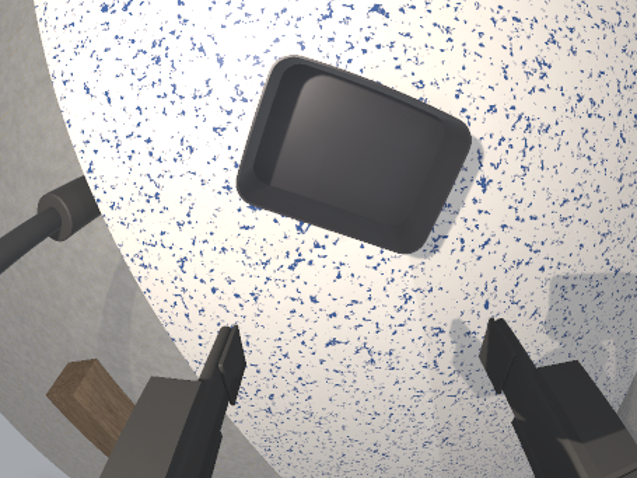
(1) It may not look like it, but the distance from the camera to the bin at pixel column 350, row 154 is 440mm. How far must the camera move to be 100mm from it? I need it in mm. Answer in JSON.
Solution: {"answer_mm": 340}
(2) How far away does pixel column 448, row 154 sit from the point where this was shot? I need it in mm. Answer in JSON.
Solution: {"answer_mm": 395}
